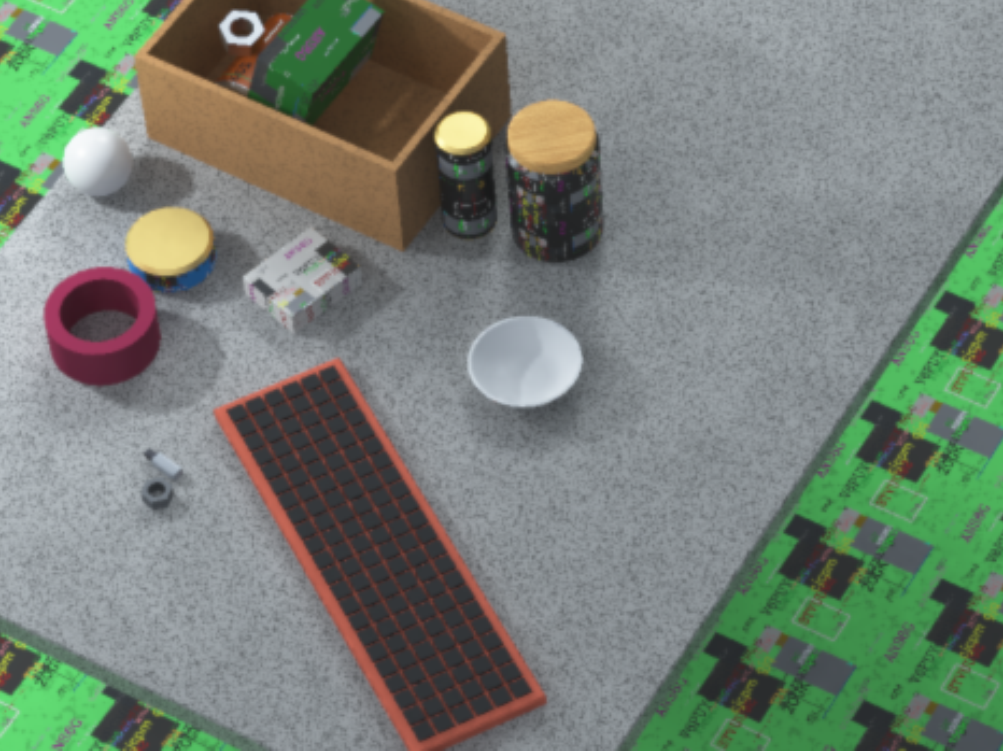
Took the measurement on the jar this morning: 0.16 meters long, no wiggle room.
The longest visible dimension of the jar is 0.16 meters.
